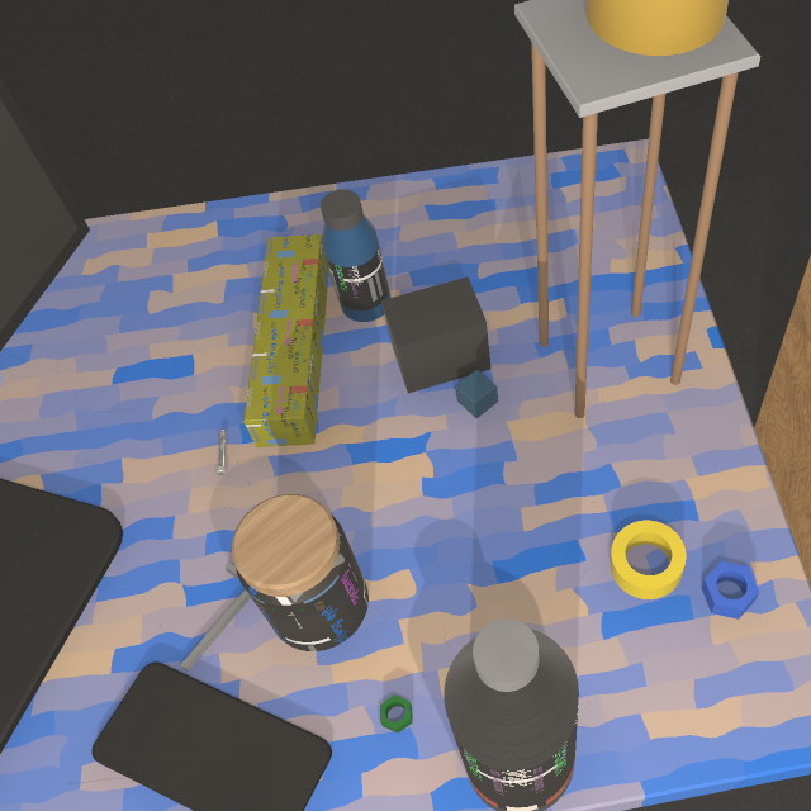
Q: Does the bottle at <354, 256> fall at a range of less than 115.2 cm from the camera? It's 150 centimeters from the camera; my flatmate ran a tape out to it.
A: no
